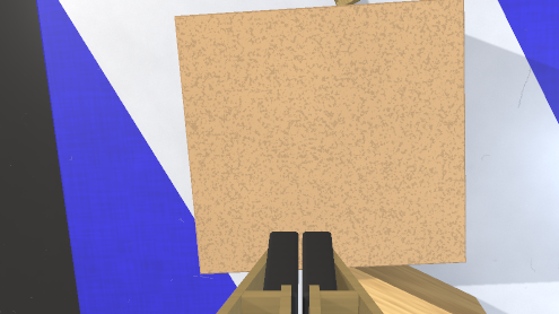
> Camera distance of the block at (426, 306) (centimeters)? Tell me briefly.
Estimated at 27.6 centimeters.
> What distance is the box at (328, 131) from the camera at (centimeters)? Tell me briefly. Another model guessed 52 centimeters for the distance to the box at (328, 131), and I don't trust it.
Roughly 21.9 centimeters.
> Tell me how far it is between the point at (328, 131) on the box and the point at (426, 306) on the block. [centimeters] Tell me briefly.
approx 13.3 centimeters
